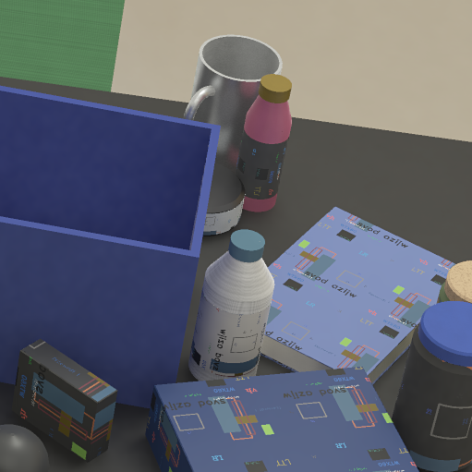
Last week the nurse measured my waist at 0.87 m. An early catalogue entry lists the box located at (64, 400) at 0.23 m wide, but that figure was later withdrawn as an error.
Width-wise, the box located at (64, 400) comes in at 0.1 m.
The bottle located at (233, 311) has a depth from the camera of 2.32 m.
